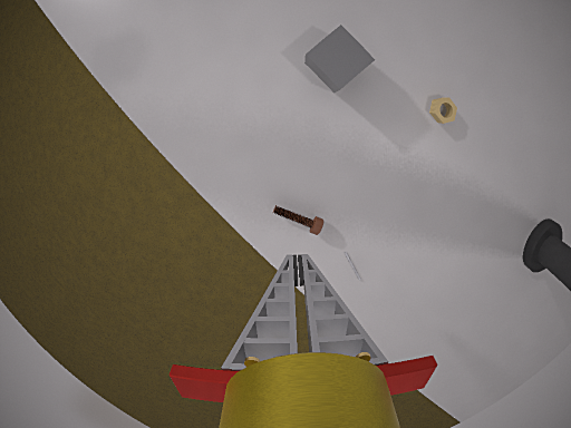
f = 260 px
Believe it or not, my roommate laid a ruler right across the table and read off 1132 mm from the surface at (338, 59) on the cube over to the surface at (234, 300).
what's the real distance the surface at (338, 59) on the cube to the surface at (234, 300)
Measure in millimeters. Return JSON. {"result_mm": 1132}
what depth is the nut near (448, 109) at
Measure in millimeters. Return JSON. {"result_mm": 169}
